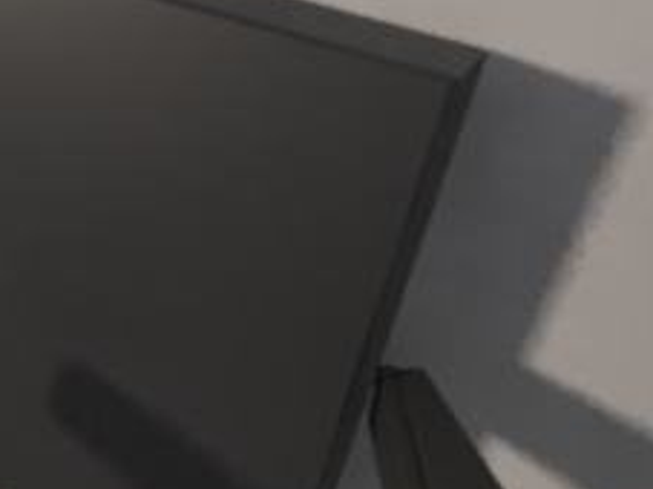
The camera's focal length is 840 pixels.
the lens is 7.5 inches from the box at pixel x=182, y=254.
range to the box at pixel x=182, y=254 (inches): 7.5
